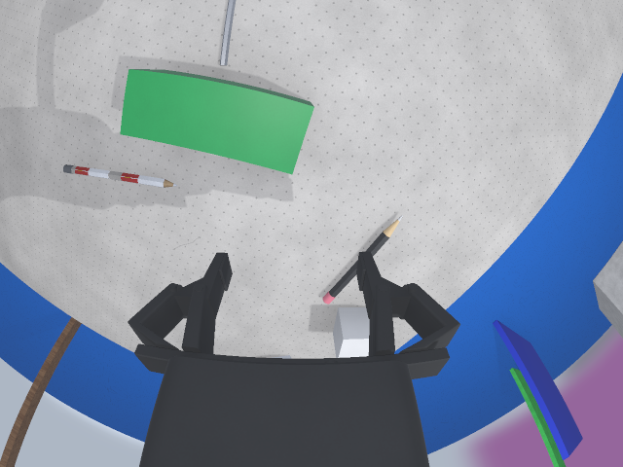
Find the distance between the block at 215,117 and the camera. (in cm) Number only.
13
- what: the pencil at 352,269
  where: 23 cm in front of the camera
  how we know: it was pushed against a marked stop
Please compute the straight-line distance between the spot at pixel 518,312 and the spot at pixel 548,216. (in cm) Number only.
68
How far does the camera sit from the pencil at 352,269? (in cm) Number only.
23
